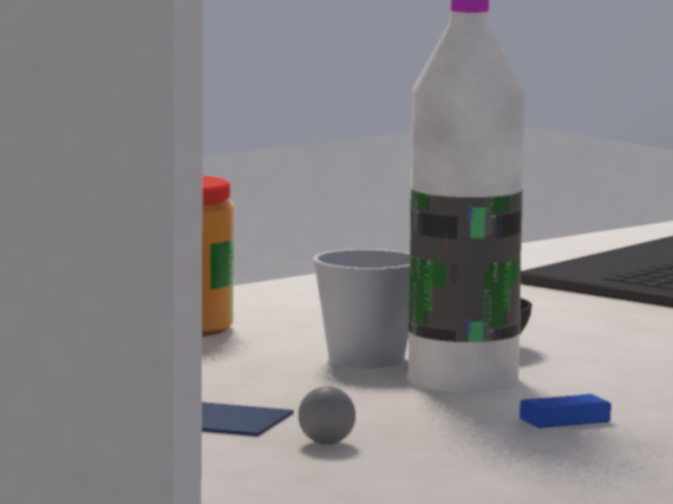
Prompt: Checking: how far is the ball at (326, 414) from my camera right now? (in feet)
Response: about 8.1 ft

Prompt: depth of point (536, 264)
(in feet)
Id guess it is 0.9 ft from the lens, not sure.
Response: about 10.5 ft

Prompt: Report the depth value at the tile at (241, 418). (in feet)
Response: about 8.4 ft

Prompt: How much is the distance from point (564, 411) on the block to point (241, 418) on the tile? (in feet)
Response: about 0.8 ft

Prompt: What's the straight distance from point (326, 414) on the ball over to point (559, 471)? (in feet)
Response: about 0.6 ft

